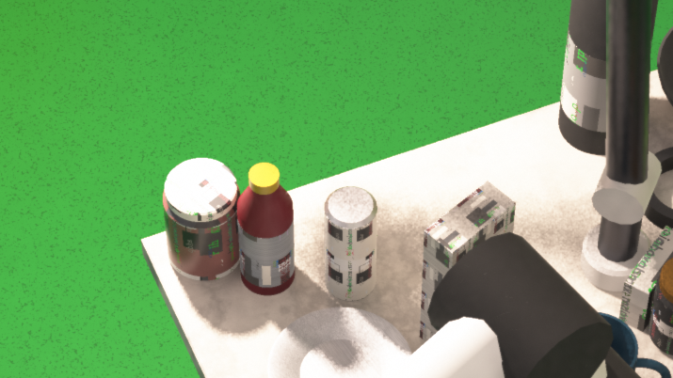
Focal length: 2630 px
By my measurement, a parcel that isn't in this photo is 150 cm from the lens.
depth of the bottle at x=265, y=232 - 263 cm.
